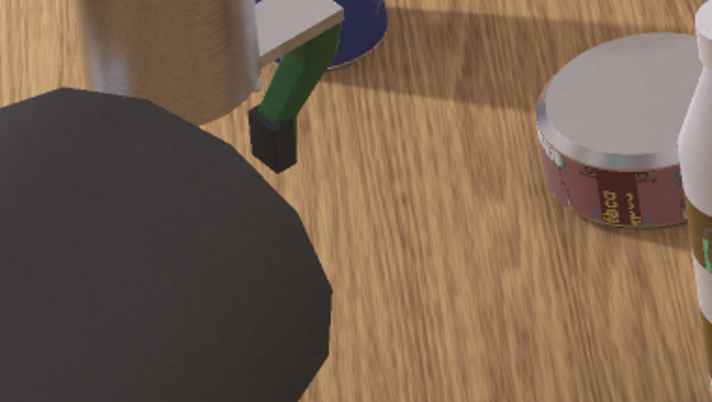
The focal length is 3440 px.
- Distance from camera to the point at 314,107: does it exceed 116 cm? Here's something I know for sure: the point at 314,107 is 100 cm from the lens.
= no
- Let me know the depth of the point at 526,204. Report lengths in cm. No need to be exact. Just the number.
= 95
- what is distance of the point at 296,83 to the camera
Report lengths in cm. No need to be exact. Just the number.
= 84
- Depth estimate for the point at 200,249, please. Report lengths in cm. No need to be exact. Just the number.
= 48
